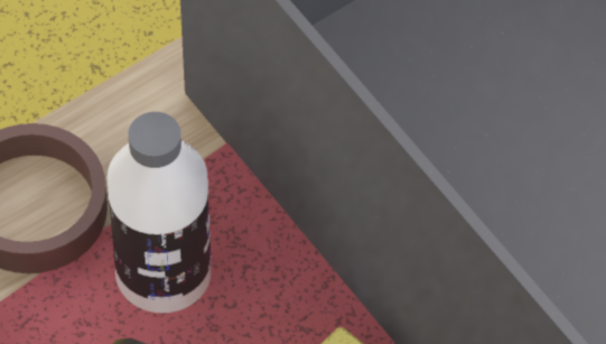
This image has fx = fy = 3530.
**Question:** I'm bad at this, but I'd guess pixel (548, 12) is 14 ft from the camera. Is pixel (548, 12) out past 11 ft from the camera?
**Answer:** No.

